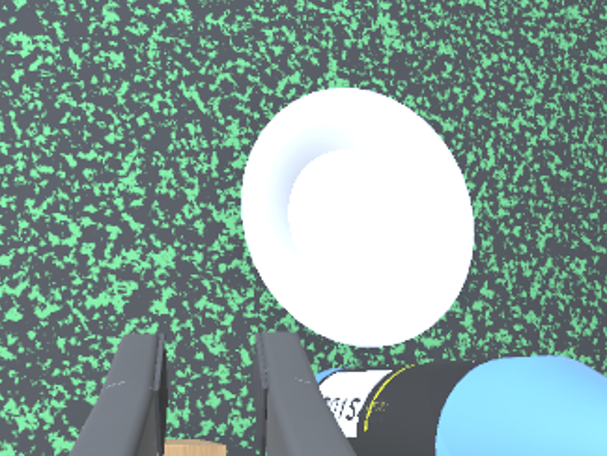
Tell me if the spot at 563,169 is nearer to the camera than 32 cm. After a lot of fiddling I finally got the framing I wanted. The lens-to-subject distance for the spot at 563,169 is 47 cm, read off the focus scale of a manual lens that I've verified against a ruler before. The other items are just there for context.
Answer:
No
